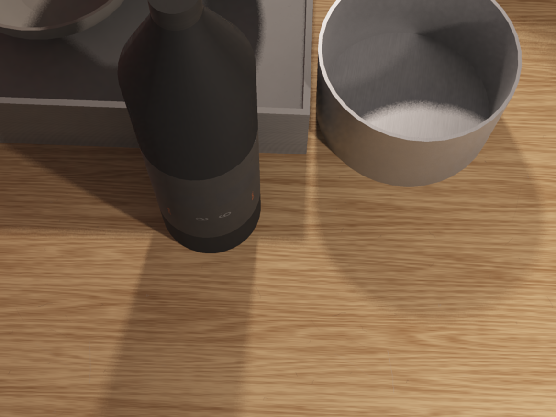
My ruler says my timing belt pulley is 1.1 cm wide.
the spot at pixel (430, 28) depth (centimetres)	80.5
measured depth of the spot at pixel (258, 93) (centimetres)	79.3
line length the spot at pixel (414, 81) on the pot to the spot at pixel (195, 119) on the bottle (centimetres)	33.9
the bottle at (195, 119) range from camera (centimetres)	51.7
